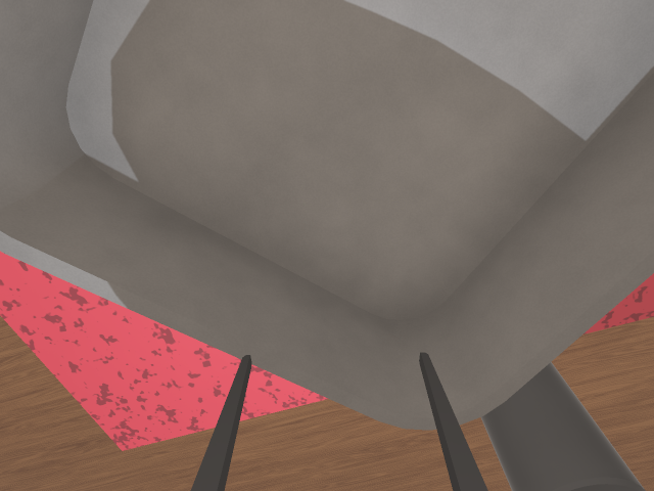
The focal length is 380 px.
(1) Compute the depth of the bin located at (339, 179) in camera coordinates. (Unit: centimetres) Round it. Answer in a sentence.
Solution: The bin located at (339, 179) has a depth from the camera of 19 centimeters.
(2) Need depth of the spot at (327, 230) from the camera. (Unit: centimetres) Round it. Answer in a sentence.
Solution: The range from the camera to the spot at (327, 230) is 20 centimeters.
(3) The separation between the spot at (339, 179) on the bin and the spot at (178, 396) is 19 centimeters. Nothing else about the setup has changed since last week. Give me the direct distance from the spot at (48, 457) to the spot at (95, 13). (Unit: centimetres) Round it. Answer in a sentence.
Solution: Measured in 3D, the distance from the spot at (48, 457) to the spot at (95, 13) is 197 centimeters.
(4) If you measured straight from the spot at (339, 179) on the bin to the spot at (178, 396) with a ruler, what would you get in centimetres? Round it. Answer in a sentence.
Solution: Measured point to point, the spot at (339, 179) on the bin and the spot at (178, 396) are 19 centimeters apart.
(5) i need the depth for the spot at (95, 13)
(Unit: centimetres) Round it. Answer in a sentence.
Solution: Seen from the camera, the spot at (95, 13) lies at a depth of 16 centimeters.
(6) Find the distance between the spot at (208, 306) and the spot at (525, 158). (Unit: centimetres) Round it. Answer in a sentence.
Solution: The direct distance between the spot at (208, 306) and the spot at (525, 158) works out to 16 centimeters.
